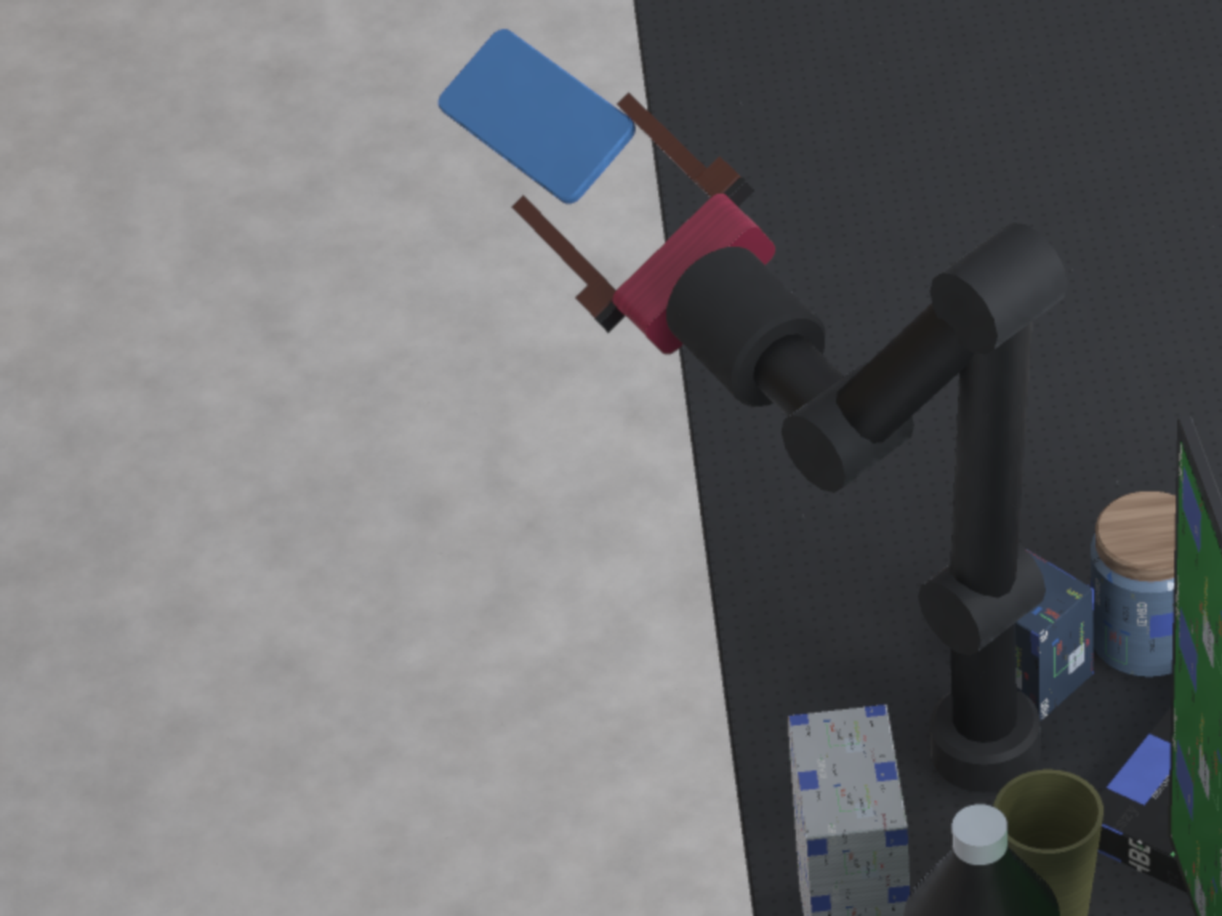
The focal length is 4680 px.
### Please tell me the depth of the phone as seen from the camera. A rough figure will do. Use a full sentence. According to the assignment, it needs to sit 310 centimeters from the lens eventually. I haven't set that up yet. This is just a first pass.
The scene depth at the phone is 297 centimeters.

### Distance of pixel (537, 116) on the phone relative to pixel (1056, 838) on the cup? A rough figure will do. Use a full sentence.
In the real scene, pixel (1056, 838) on the cup and pixel (537, 116) on the phone are separated by 57 centimeters, point to point.

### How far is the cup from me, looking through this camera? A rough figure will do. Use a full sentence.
The cup is at a depth of 290 centimeters.

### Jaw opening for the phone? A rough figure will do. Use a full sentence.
The span of the phone from edge to edge is 7 centimeters.

